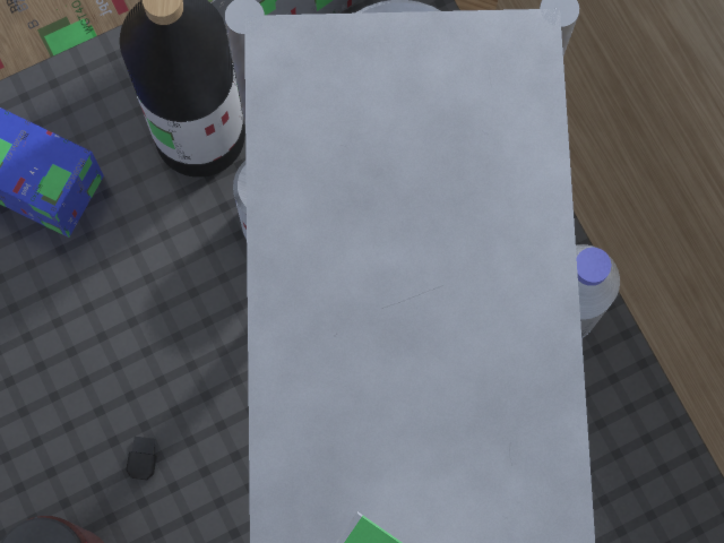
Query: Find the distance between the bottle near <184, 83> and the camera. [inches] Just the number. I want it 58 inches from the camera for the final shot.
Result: 47.8
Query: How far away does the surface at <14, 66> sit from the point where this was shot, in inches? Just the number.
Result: 94.5
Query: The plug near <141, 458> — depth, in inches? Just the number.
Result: 53.7
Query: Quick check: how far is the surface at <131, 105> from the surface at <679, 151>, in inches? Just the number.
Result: 22.8
